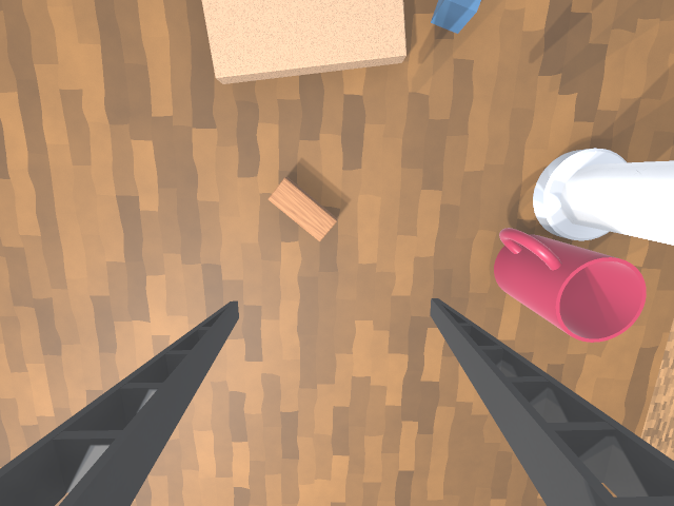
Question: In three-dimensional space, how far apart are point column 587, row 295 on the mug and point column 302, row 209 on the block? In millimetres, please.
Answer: 281 mm

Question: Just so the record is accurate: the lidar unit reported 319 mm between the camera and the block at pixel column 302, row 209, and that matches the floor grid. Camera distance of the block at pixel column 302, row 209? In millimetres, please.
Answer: 319 mm

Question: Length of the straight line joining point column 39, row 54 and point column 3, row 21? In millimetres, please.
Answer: 38 mm

